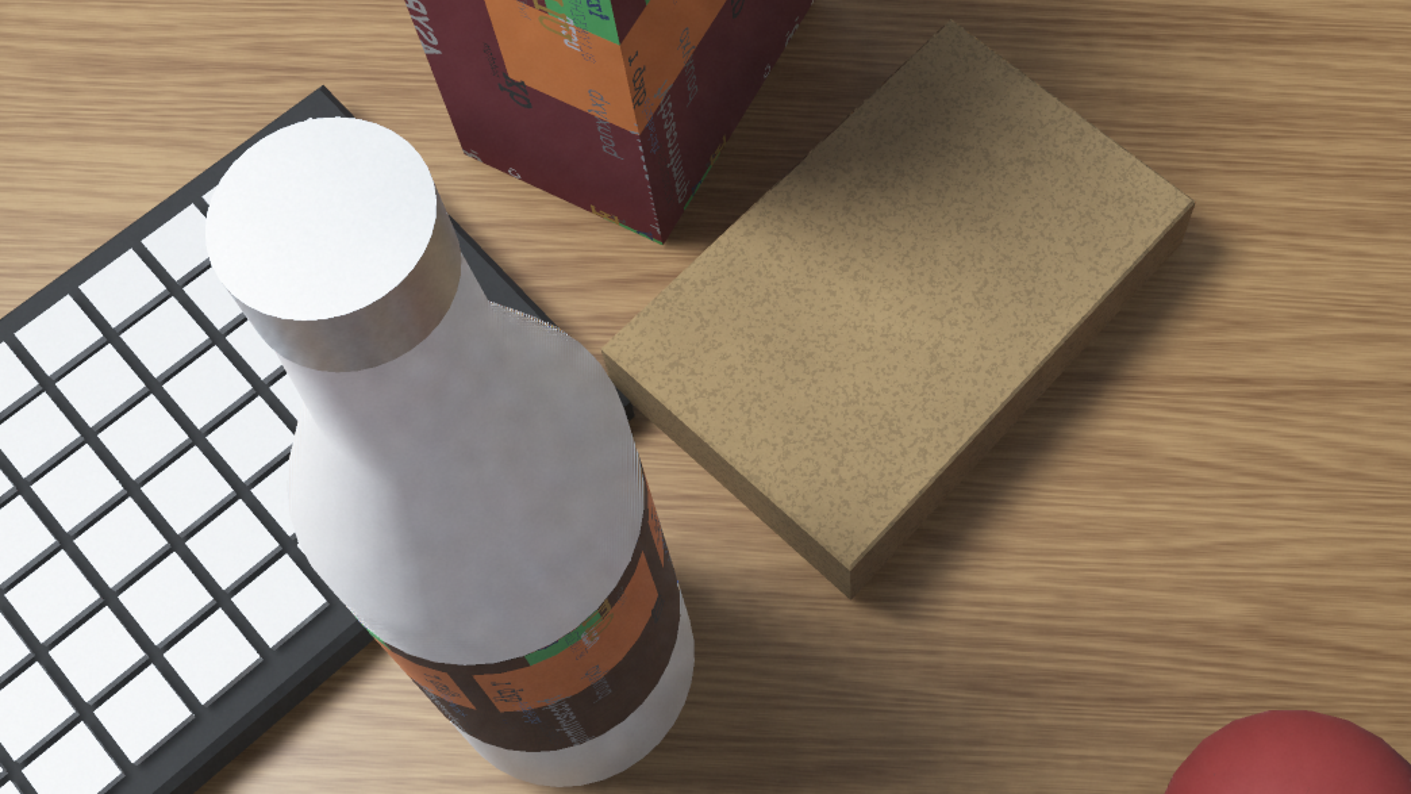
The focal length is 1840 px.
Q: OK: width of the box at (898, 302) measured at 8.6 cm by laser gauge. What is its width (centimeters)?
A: 8.6 cm
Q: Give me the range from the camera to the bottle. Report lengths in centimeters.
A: about 28.2 cm
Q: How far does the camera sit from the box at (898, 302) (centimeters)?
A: about 45.9 cm
